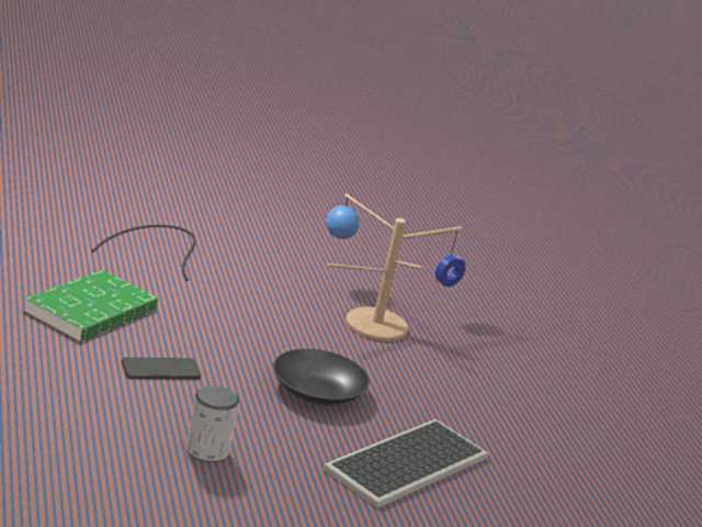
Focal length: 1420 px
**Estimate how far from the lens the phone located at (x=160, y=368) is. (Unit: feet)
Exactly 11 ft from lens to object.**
11 ft

